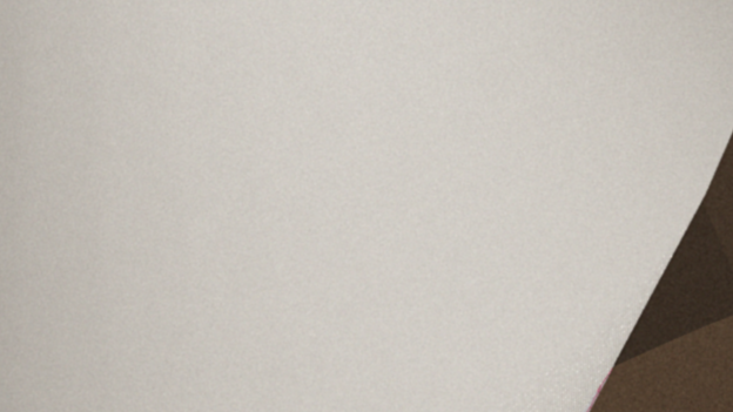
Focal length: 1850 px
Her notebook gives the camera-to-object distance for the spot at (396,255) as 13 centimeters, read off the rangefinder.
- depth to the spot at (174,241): 12 centimeters
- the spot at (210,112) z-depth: 12 centimeters
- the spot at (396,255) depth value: 13 centimeters
